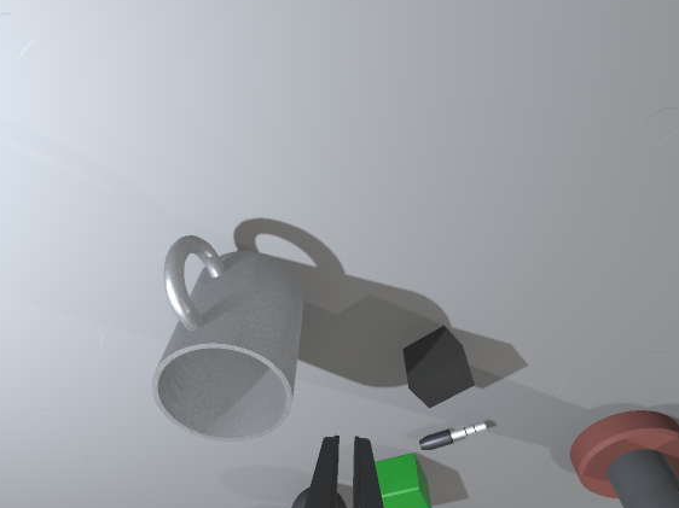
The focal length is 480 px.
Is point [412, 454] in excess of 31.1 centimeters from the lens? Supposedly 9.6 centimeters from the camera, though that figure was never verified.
Yes.
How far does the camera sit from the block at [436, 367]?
31.7 centimeters.
